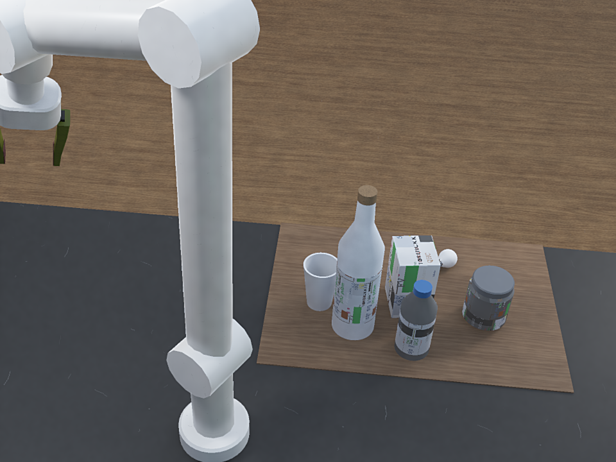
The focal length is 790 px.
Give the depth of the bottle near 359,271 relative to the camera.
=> Roughly 1283 millimetres.
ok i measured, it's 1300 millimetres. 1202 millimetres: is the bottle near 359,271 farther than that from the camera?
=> Yes.
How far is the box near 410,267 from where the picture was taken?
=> Roughly 1373 millimetres.
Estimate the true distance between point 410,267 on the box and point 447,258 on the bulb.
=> Roughly 191 millimetres.
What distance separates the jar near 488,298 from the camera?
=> Roughly 1385 millimetres.
